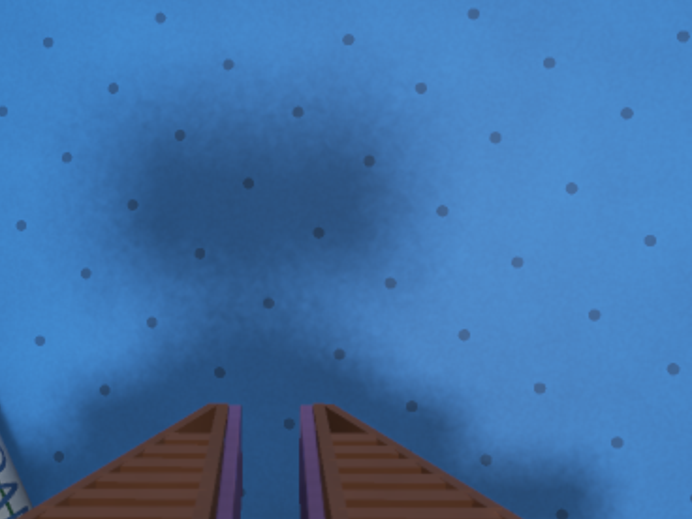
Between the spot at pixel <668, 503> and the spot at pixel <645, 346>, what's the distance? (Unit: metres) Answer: 0.027
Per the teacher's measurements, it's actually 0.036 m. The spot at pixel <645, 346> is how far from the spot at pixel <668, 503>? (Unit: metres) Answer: 0.036
